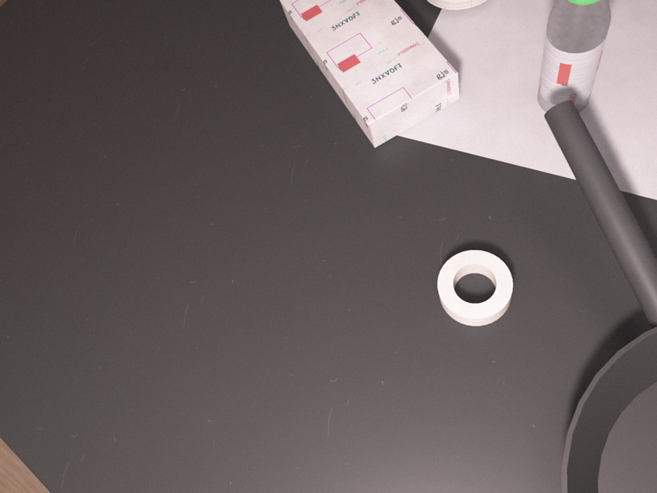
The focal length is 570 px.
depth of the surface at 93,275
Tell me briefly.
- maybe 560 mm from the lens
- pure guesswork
Close to 540 mm.
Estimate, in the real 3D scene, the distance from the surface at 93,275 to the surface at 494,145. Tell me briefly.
389 mm or so.
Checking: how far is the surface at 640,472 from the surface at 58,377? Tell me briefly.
Roughly 465 mm.
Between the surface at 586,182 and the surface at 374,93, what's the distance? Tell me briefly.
About 197 mm apart.
